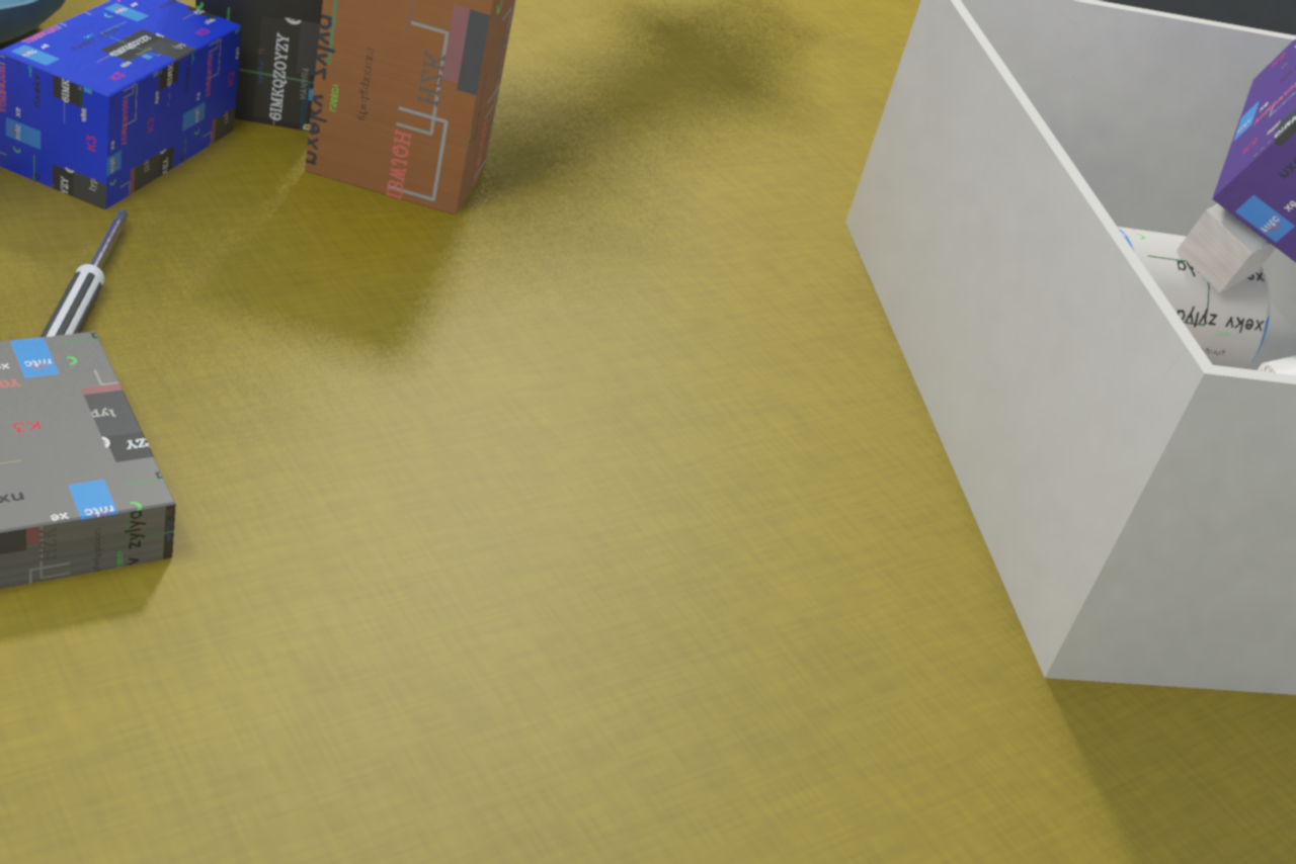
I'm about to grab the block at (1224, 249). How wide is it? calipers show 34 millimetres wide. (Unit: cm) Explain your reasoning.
Real size ≈ 3.4 cm, as given
There's nothing to calculate: the width is 3.4 cm.
